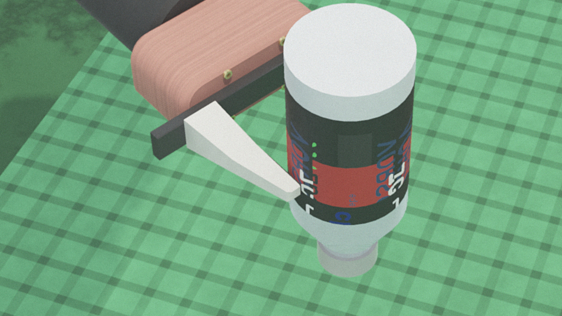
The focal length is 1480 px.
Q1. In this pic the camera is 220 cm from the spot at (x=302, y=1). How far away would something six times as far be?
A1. 1320 cm

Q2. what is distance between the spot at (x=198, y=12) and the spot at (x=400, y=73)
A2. 12.1 cm

